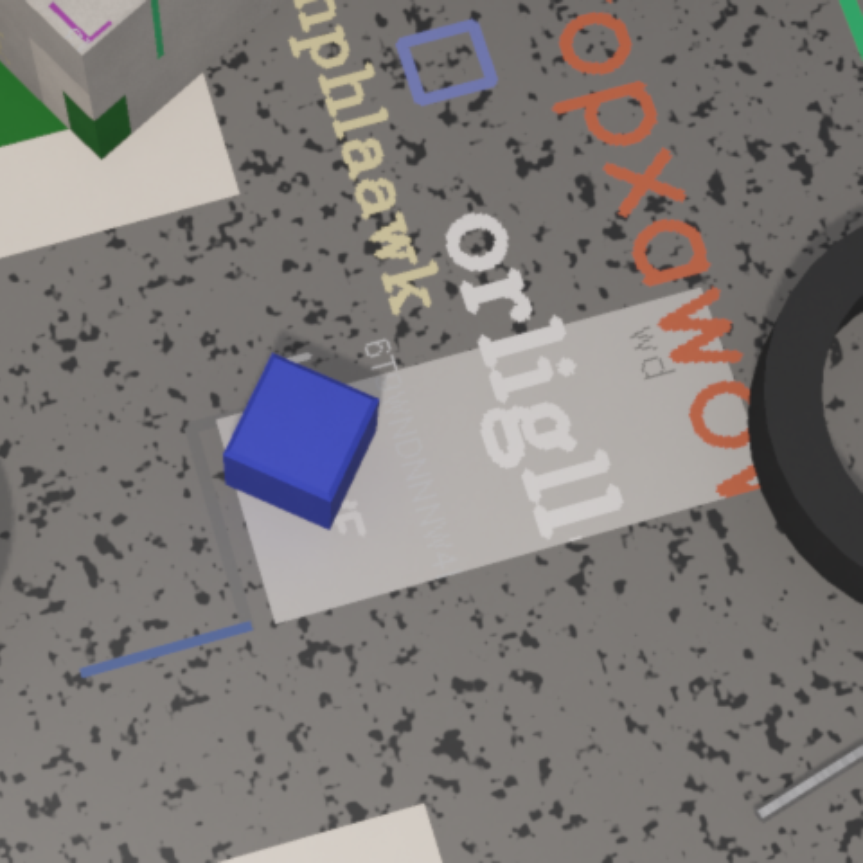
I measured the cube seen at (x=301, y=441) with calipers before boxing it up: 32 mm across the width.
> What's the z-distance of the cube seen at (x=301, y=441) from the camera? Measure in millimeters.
614
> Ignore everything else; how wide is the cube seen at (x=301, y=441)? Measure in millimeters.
32
